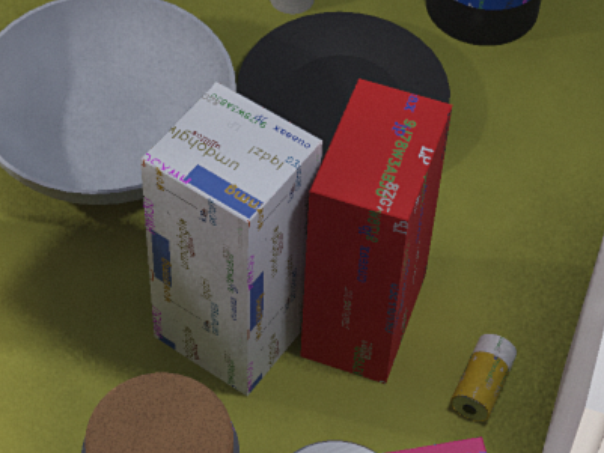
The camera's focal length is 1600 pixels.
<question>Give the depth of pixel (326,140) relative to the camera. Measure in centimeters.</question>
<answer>114.5</answer>
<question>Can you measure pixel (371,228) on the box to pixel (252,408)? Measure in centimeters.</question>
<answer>17.7</answer>
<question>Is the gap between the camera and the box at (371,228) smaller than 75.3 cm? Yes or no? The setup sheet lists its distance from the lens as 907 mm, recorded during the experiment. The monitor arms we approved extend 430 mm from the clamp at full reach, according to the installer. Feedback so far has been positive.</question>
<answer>no</answer>
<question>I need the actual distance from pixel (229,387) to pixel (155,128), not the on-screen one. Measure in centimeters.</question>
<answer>21.6</answer>
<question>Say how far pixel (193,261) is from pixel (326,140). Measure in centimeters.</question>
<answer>23.3</answer>
